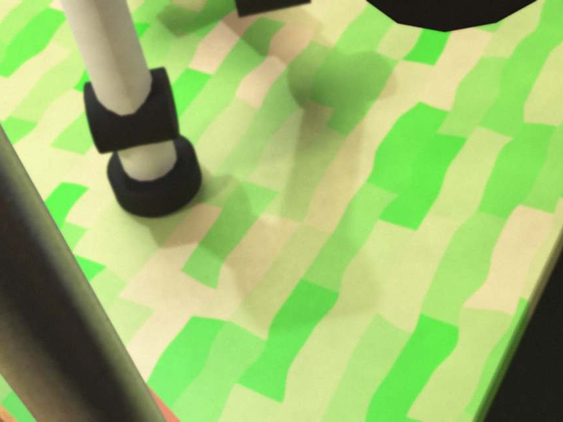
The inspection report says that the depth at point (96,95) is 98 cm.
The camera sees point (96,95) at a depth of 98 cm.
